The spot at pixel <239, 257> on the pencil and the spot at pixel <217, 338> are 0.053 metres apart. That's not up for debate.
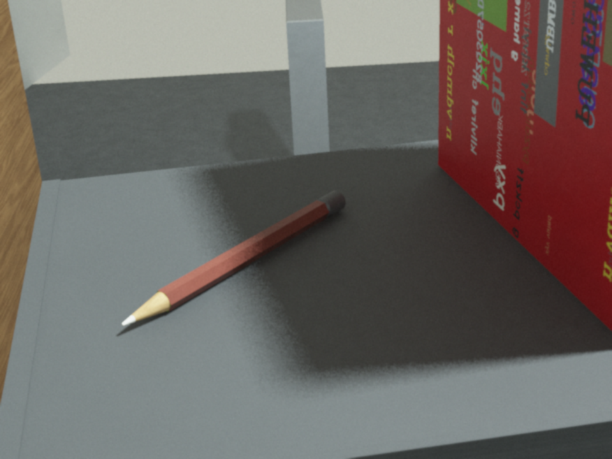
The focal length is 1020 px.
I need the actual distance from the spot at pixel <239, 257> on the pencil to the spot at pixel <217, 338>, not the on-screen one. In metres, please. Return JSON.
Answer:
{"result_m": 0.053}
